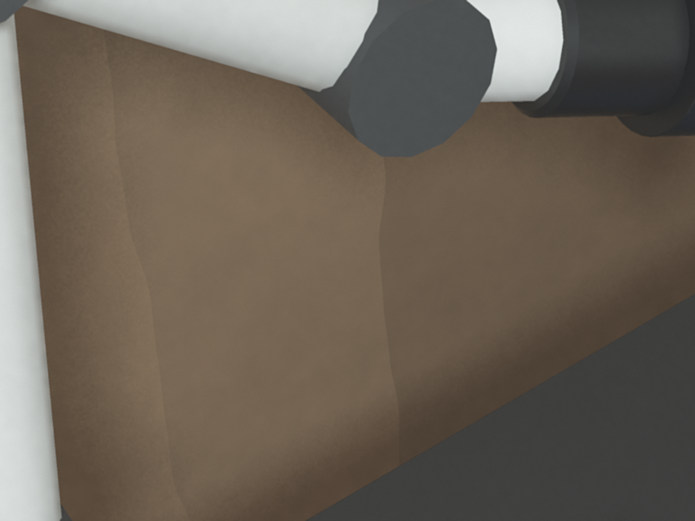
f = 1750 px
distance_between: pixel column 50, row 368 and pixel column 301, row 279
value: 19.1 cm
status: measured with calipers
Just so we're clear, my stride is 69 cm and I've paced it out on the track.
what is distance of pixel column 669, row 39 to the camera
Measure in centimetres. 69.7
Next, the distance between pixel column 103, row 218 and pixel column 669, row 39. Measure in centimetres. 45.4
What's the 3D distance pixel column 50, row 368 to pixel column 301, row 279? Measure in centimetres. 19.1
